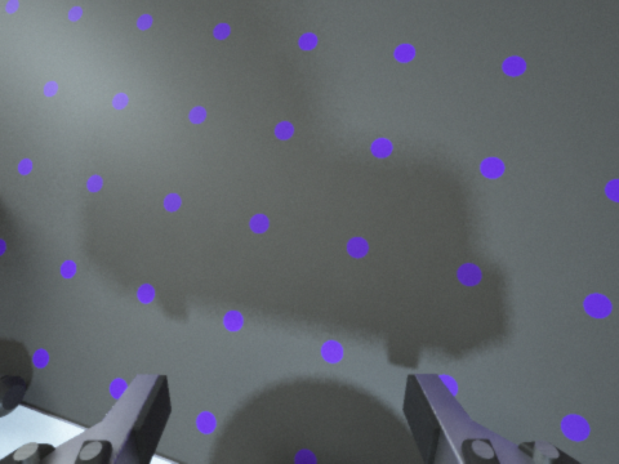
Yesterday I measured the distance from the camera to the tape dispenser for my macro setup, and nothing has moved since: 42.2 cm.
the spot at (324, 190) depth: 13.3 cm.
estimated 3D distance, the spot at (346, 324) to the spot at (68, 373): 12.5 cm.
